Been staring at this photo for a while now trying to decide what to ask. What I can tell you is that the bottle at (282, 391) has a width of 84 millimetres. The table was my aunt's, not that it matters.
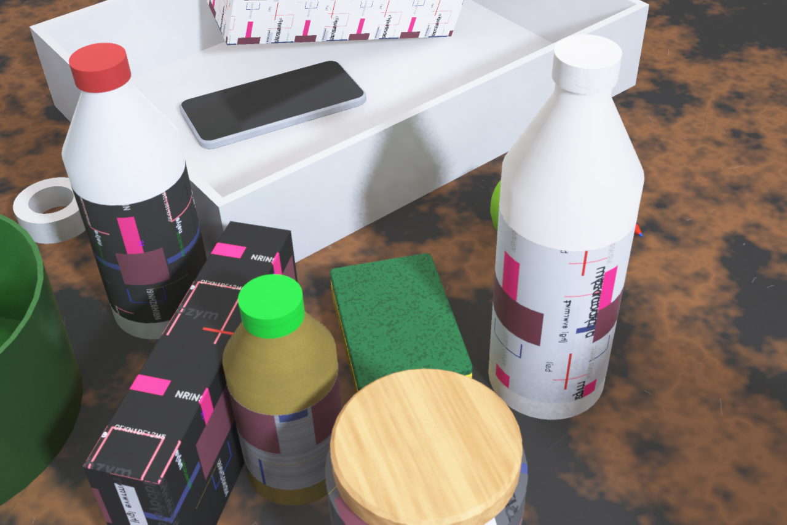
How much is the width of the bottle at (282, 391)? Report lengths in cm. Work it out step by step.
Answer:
Real span = 8.4 cm (your figure)
So the width is 8.4 cm.
